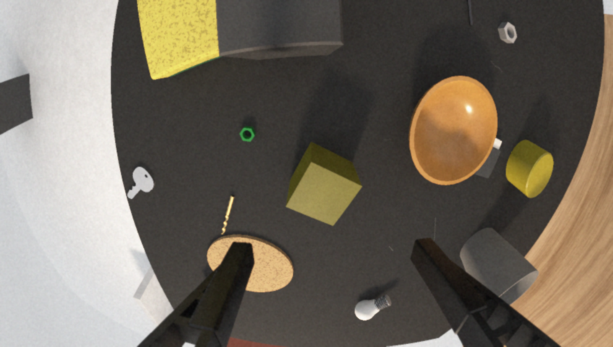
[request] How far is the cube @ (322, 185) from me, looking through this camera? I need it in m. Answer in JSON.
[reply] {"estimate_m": 0.133}
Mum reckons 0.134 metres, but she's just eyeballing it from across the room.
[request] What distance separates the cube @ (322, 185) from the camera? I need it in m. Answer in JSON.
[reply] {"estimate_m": 0.133}
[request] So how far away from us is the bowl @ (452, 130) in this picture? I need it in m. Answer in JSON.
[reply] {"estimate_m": 0.145}
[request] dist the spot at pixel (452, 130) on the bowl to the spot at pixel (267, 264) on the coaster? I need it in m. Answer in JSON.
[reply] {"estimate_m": 0.216}
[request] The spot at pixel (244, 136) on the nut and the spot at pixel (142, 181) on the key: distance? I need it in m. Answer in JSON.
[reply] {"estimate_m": 0.122}
